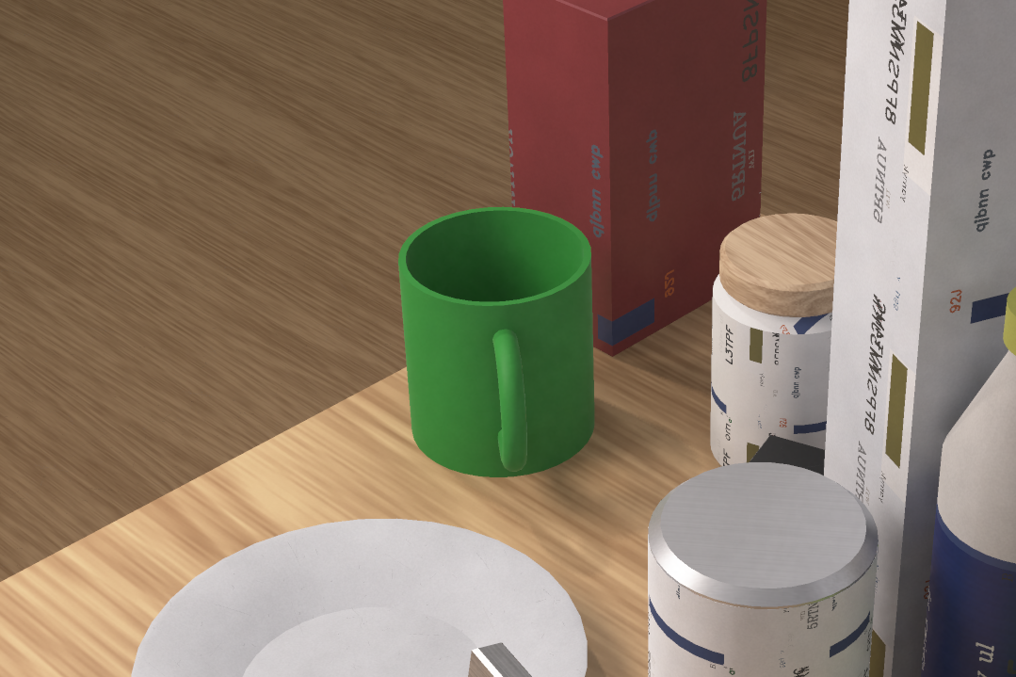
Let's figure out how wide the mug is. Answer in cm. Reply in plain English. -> The true width of the mug is 7.7 centimetres.
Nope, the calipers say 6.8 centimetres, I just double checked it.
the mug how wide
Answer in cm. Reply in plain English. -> The width of the mug is 6.8 centimetres.
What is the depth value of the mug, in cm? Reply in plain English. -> Relative to the camera, the mug sits at a depth of 74.5 centimetres.
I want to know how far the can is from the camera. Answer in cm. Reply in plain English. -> The camera depth at the can is 59 centimetres.
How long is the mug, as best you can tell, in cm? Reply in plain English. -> The span of the mug along its longest direction is 10.1 centimetres.
